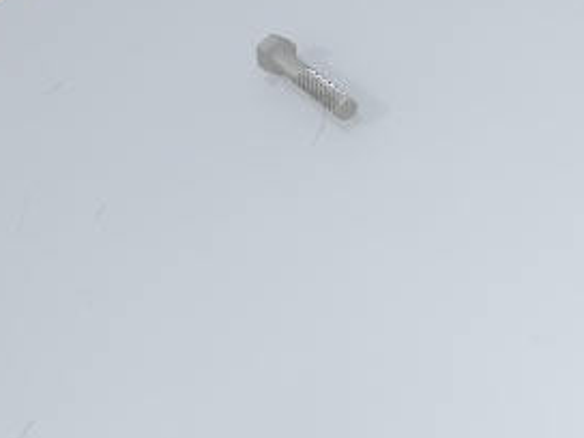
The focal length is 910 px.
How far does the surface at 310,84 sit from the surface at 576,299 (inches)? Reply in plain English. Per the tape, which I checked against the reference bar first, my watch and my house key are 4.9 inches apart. I get 3.7 inches.
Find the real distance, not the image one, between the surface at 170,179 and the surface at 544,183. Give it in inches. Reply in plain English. Close to 4.1 inches.
